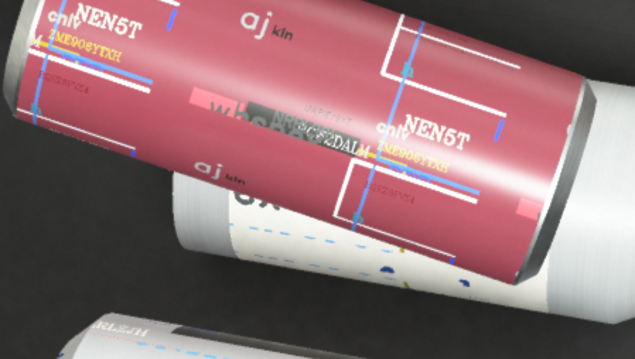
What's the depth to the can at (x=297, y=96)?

65.5 cm

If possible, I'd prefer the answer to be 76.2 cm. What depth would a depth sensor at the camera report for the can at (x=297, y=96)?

65.5 cm

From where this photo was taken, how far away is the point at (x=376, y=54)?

65.9 cm

